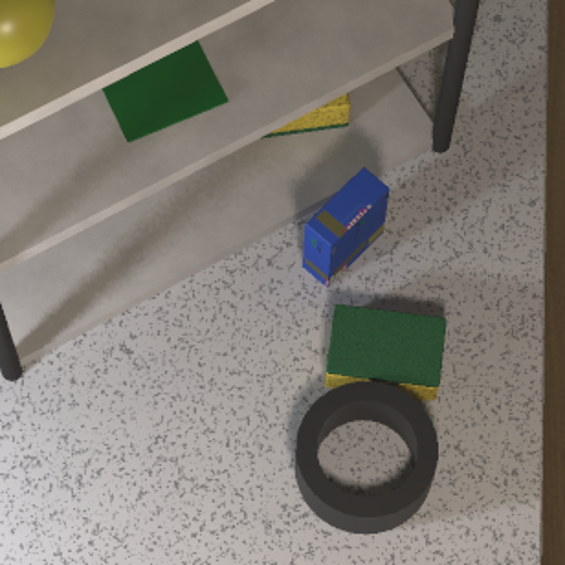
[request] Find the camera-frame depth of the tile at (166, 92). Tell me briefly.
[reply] It's roughly 1.42 m from the lens.
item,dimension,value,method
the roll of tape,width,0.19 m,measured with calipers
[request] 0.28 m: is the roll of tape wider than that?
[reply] No
